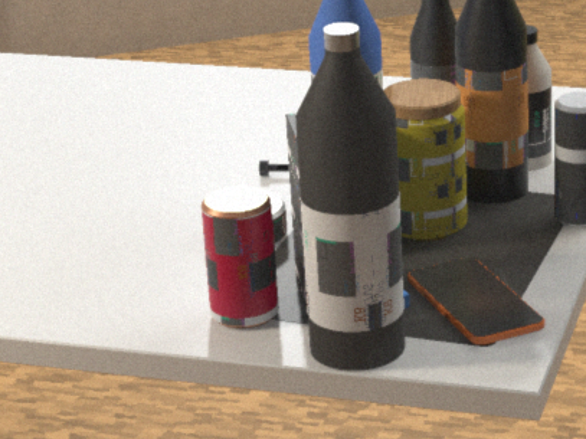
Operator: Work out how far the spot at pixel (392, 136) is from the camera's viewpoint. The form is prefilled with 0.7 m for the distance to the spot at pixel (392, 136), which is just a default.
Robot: 1.6 m
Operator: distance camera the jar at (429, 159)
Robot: 1.9 m
